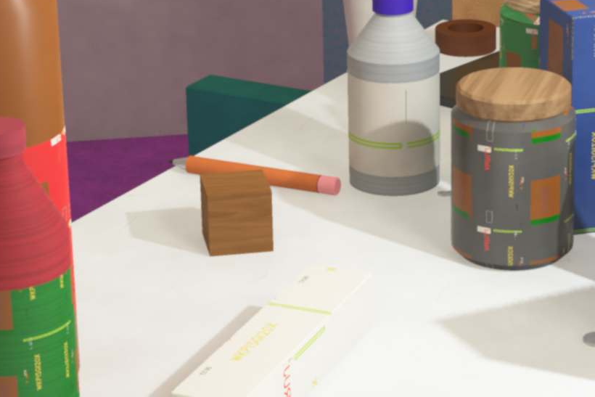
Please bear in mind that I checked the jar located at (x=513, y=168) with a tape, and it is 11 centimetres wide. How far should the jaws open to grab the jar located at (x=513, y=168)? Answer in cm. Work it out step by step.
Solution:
Physical size ≈ 11.0 cm (your figure)
Answer: 11.0 cm
